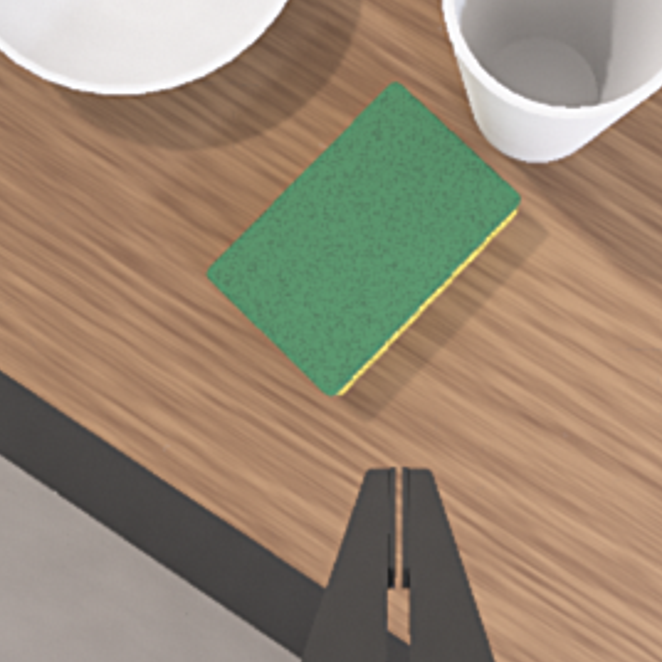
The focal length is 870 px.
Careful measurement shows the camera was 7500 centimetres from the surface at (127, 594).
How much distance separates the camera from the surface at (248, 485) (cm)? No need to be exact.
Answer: Maybe 34 centimetres.
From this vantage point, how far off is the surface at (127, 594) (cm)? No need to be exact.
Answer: I think there's been a mix-up: it looks like 111 centimetres, not 7500 centimetres.
